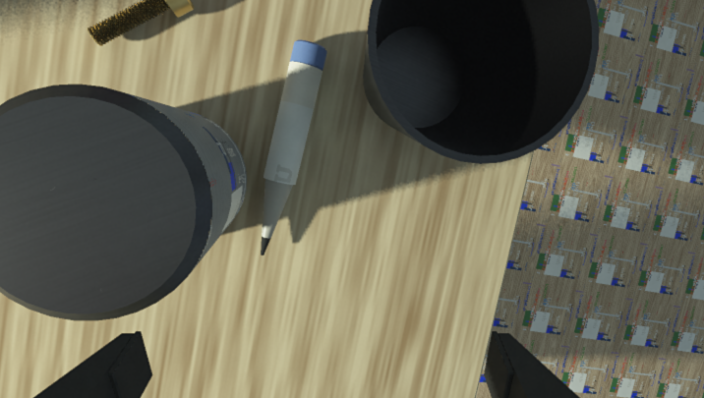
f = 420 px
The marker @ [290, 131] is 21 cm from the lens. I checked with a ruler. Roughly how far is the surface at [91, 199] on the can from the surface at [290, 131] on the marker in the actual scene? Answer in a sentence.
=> As the crow flies, the surface at [91, 199] on the can to the surface at [290, 131] on the marker is 10.4 cm.
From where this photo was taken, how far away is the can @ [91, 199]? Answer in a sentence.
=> Relative to the camera, the can @ [91, 199] sits at a depth of 12.1 cm.
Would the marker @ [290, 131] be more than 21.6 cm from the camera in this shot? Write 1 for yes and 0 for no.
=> 0
